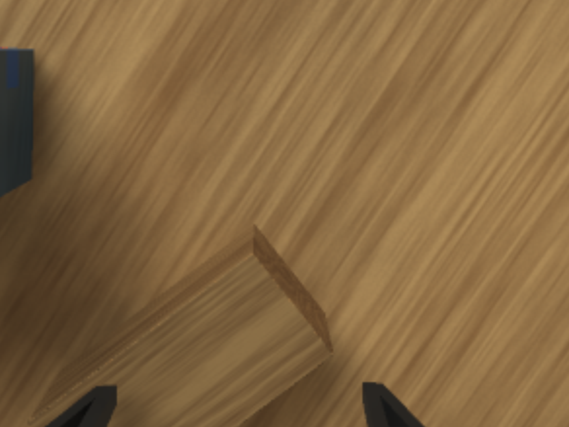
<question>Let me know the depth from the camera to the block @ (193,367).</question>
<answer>16.6 cm</answer>
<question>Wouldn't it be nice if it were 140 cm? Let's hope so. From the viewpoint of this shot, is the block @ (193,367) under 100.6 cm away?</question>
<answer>yes</answer>
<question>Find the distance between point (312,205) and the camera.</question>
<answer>18.6 cm</answer>
